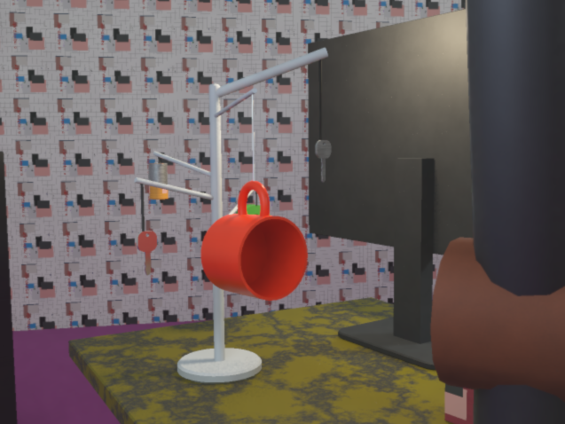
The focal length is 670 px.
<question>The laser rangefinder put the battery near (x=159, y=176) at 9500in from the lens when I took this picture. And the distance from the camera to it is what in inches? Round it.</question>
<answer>That 9500in doesn't fit this picture. I'd estimate 36in.</answer>
